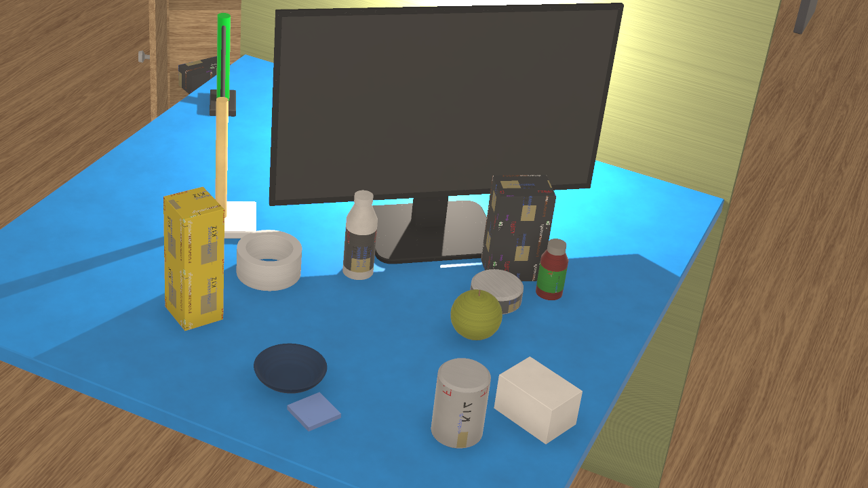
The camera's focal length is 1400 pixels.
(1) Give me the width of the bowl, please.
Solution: around 0.1 meters
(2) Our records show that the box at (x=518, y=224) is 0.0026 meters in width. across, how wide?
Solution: It looks closer to 0.1 meters, so I'd double-check that 0.0026 meters.
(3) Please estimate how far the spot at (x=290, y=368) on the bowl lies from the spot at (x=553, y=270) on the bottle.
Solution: around 0.5 meters
